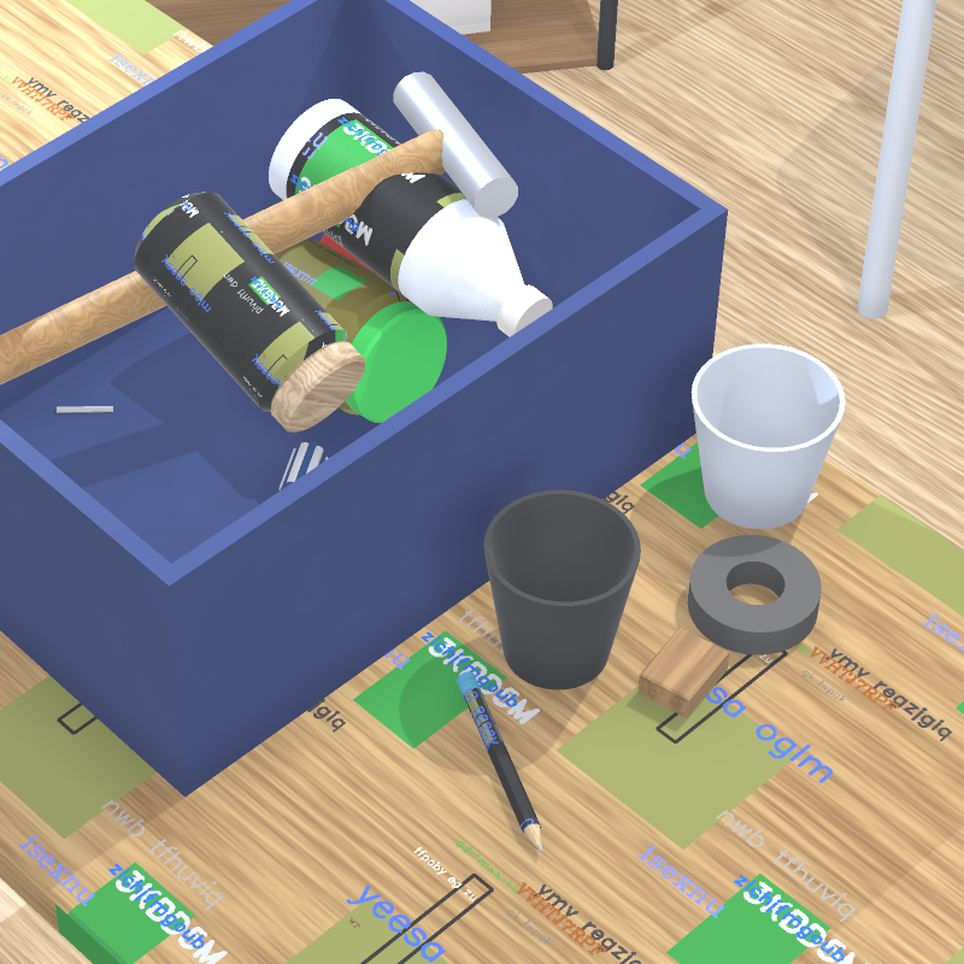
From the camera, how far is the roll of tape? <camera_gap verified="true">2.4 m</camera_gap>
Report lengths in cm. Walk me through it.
Depth ≈ 240.0 cm (given)
Answer: 240.0 cm
